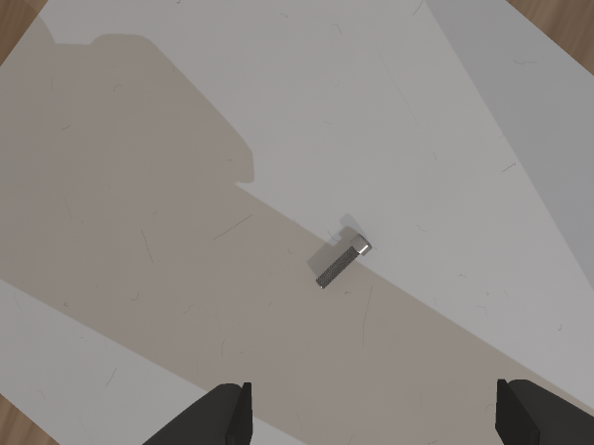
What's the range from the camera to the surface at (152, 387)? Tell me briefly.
Approximately 27.2 cm.
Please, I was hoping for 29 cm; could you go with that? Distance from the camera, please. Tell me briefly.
Around 27.2 cm.
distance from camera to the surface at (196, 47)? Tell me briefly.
Estimated at 25.2 cm.
